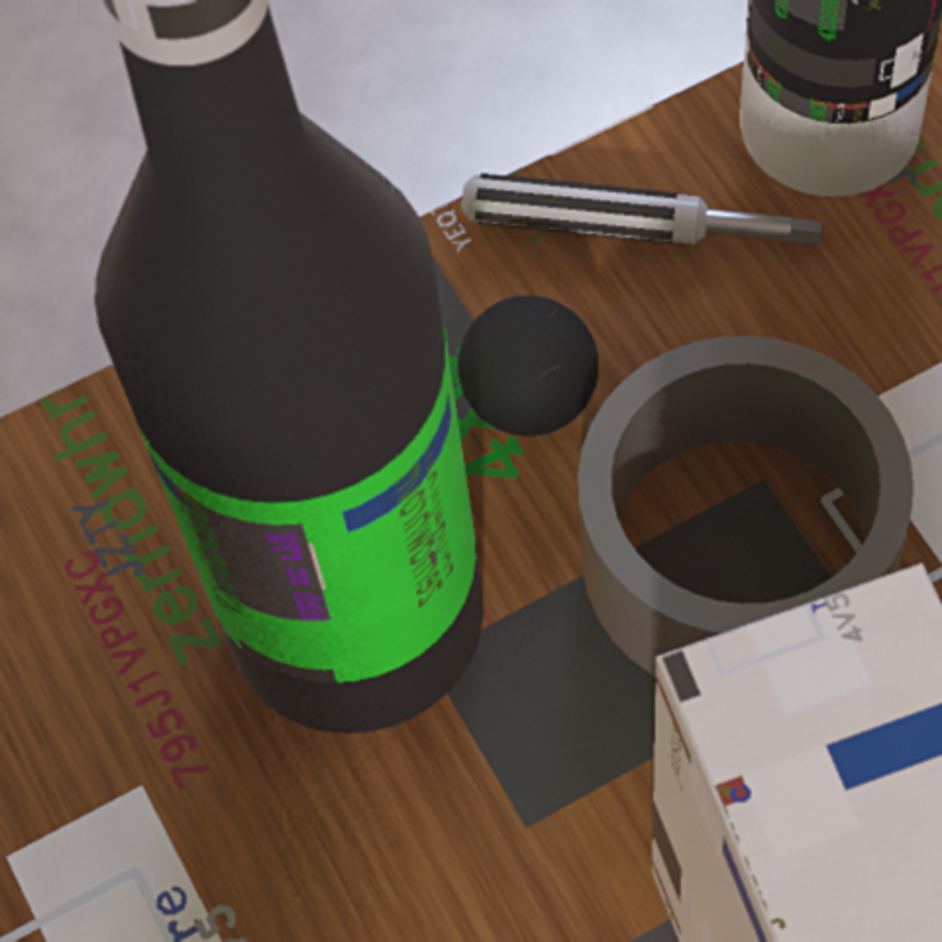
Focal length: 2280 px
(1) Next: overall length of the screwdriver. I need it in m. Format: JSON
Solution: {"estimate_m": 0.115}
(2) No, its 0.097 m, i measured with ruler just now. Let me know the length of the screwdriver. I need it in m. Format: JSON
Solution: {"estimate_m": 0.097}
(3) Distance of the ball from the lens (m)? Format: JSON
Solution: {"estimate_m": 0.565}
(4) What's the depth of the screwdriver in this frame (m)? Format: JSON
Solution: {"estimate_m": 0.611}
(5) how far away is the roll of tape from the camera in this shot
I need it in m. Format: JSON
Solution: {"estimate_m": 0.577}
